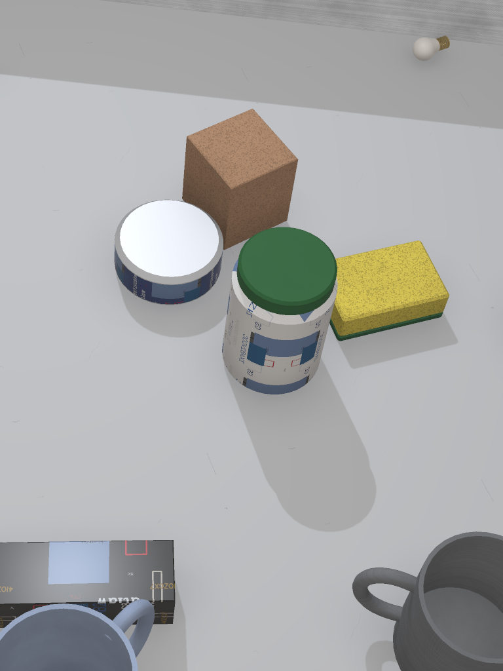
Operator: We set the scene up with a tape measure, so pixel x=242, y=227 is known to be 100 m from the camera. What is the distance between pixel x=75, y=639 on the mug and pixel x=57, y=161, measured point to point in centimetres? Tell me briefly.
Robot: 45.3 centimeters or so.
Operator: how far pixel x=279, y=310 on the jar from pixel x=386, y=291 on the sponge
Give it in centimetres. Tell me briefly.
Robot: Roughly 14.7 centimeters in a straight line.
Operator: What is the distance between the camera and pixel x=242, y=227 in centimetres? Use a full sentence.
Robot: I think there's been a mix-up: it looks like 100.2 centimeters, not 100 m.
